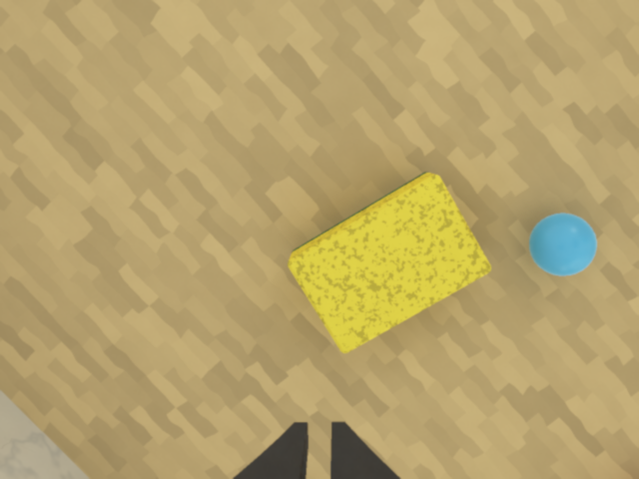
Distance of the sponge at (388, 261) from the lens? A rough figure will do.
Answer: 13 inches.
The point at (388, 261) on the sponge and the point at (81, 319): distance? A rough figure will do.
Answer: 8 inches.
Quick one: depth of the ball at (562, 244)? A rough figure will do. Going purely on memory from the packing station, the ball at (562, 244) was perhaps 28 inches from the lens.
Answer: 13 inches.
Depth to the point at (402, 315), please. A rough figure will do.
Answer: 14 inches.
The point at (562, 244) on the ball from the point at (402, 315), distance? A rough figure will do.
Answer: 4 inches.
